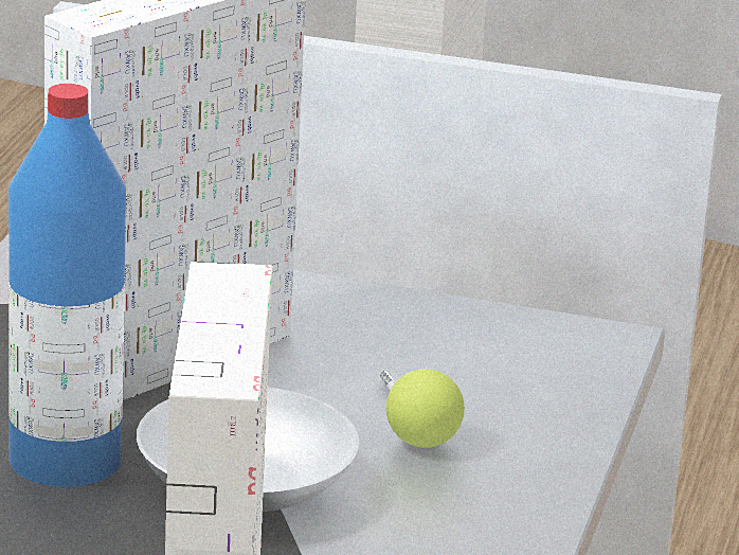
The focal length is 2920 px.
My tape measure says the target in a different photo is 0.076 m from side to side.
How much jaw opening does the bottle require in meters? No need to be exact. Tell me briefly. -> About 0.1 m.
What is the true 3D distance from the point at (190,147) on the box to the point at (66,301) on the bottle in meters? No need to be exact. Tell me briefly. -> 0.2 m or so.
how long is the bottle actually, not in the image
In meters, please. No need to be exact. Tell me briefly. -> It's about 0.3 m long.
